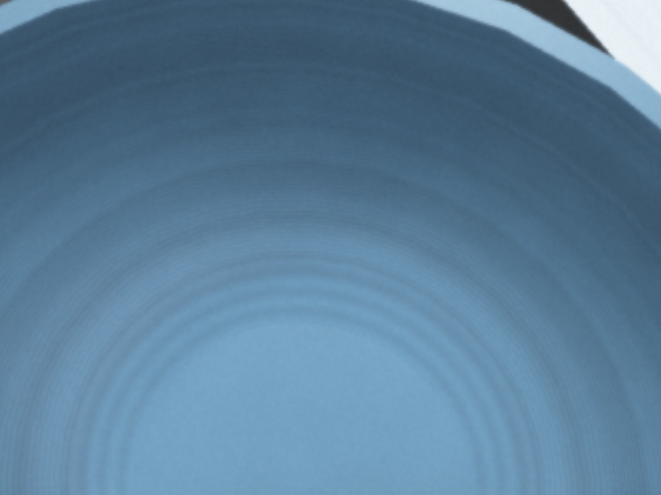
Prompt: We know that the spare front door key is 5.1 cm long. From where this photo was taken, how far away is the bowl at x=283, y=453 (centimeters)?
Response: 15.3 cm

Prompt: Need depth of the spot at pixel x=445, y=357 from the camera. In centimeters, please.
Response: 14.9 cm

